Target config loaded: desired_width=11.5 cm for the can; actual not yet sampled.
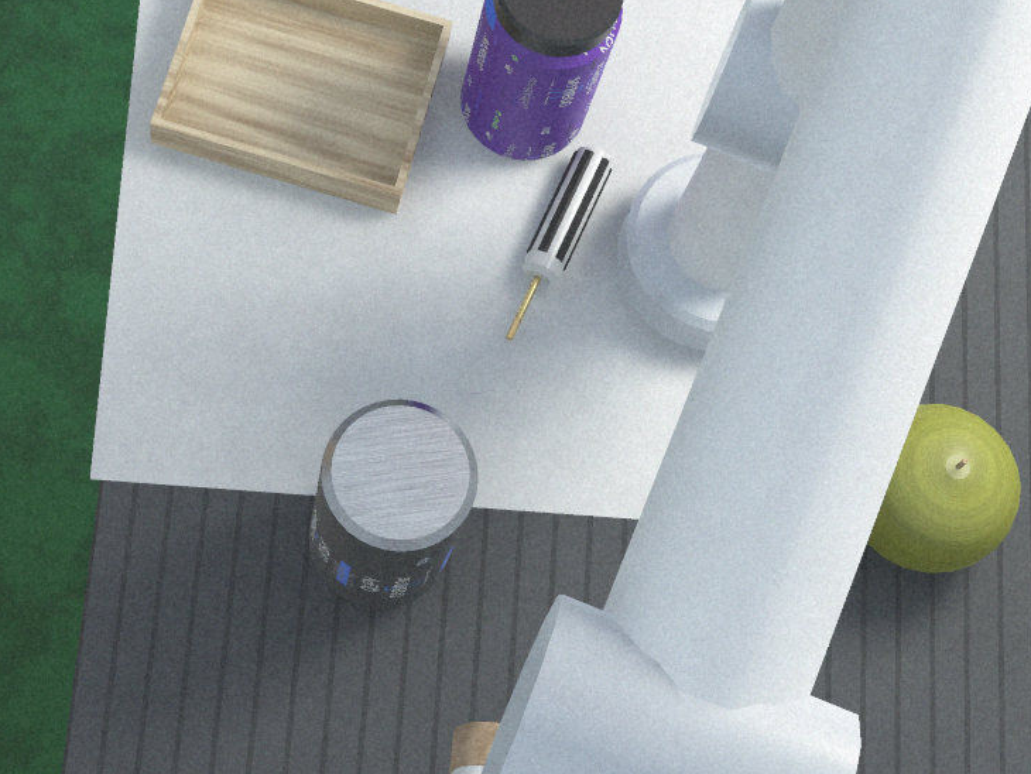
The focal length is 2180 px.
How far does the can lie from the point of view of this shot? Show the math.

Physical size ~ 6.3 cm
Endpoints: (318, 480), (461, 528)
Apparent size = sqrt((461 - 318)**2 + (528 - 480)**2) = 151 px
Depth = focal length * physical size / apparent size = 2180 * 6.3 / 151 = 91.0 cm
